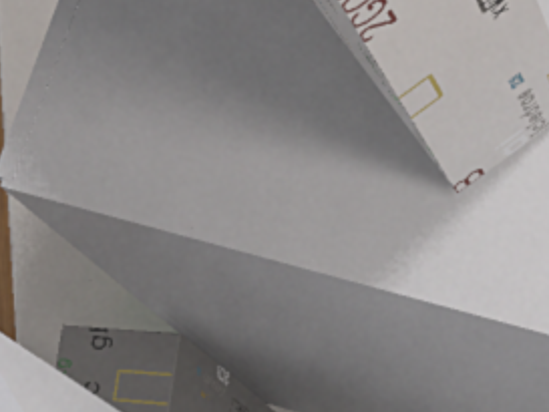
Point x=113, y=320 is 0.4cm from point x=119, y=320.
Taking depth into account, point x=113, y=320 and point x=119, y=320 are 0.4cm apart.
